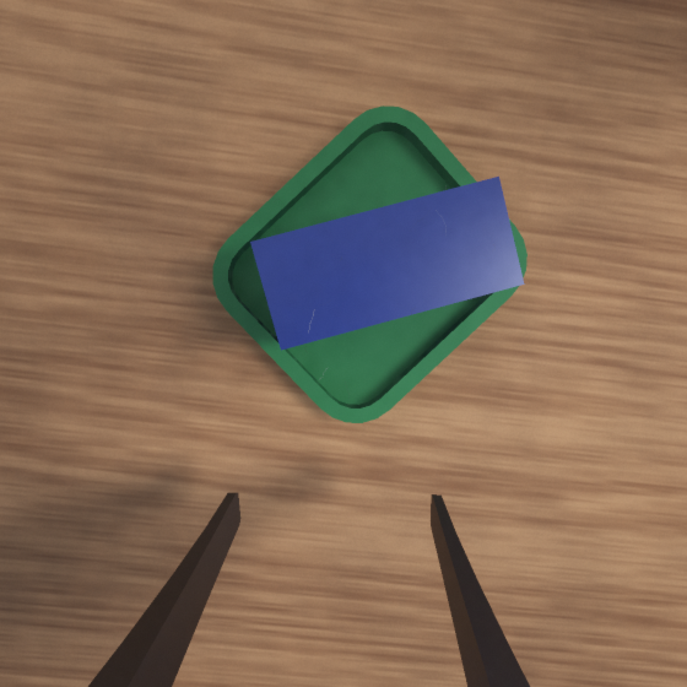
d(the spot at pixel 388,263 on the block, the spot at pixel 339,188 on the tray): 6 centimetres
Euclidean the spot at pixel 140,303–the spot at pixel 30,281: 4 centimetres
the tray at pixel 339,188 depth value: 16 centimetres
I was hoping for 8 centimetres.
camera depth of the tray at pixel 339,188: 16 centimetres
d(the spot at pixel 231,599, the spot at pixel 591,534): 16 centimetres
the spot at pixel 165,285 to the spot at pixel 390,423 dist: 11 centimetres
